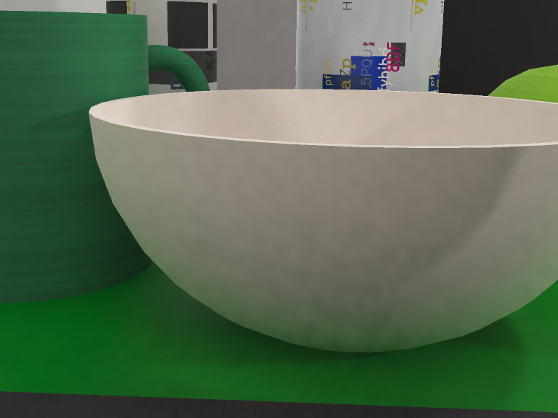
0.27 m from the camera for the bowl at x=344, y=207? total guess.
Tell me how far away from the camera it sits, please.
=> Roughly 0.163 m
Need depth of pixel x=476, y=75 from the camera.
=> Roughly 0.773 m
